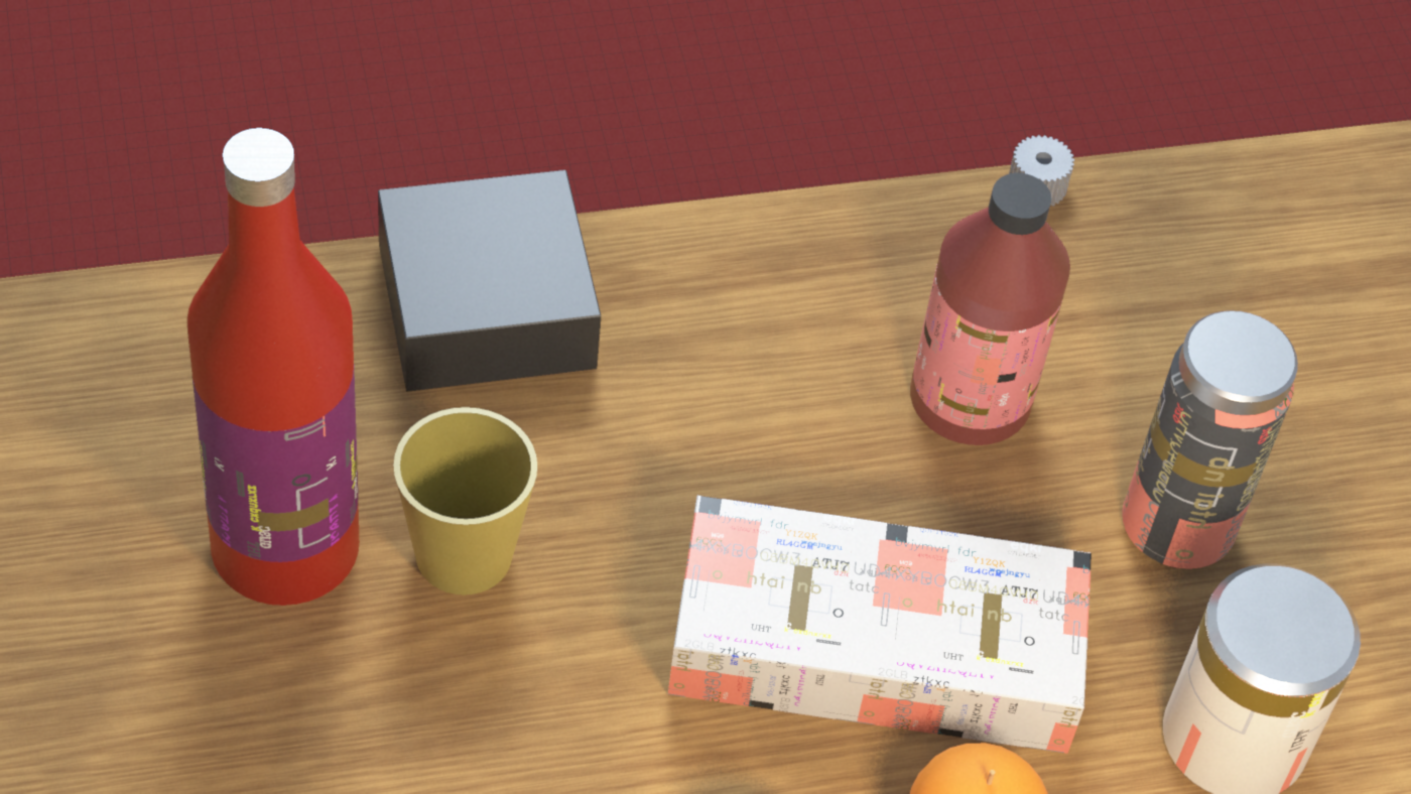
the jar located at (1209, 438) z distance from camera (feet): 4.7
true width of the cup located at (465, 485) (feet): 0.2
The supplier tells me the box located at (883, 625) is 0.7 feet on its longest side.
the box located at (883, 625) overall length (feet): 0.7
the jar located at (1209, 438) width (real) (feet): 0.2
